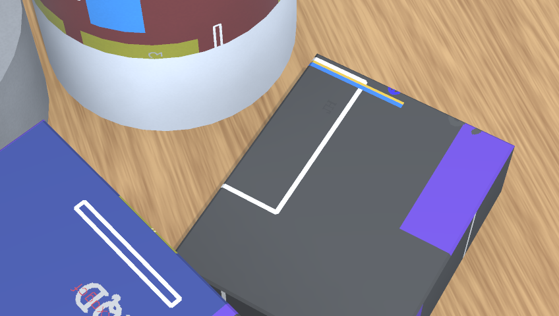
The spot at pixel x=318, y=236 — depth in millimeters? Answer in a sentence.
It's about 342 mm away.
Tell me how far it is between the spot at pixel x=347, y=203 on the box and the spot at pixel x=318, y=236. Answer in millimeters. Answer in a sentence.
I'd say 14 mm.
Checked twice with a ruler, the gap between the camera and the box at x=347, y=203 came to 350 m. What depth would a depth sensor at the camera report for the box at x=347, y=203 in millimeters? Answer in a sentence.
That 350 m doesn't fit this picture. I'd estimate 347 mm.
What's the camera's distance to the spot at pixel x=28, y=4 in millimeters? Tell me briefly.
424 mm from the camera.
